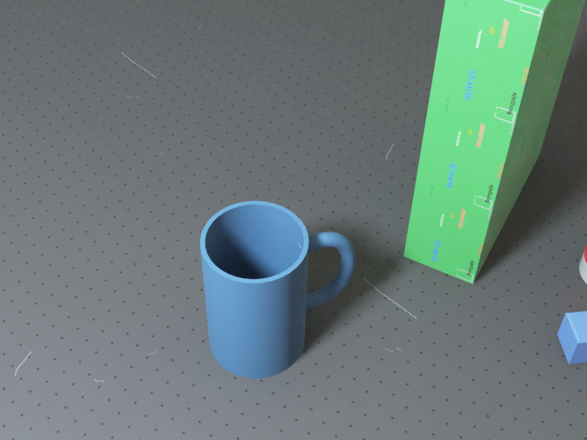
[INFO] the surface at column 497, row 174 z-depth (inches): 22.7
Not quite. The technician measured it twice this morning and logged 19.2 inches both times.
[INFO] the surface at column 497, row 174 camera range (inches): 19.2
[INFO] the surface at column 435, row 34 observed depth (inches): 28.6
